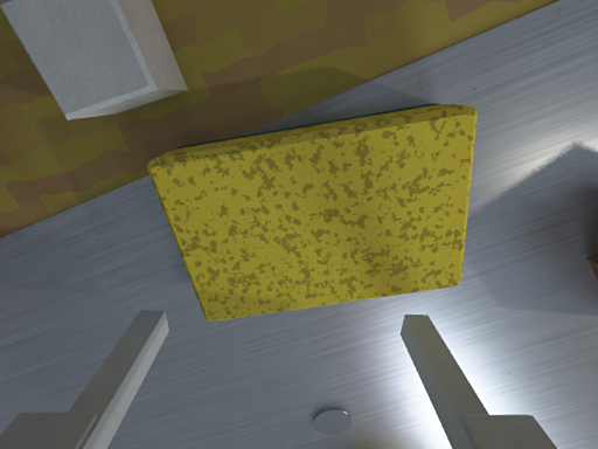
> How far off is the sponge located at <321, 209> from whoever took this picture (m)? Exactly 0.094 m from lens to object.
0.094 m
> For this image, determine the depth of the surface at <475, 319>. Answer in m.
0.15 m
